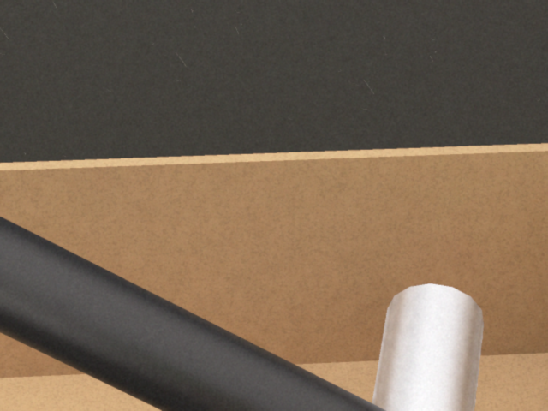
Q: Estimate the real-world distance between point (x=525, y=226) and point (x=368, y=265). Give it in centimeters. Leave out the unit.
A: 4.8
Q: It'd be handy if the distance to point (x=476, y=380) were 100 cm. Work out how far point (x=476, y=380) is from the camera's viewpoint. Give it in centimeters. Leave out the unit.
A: 43.9
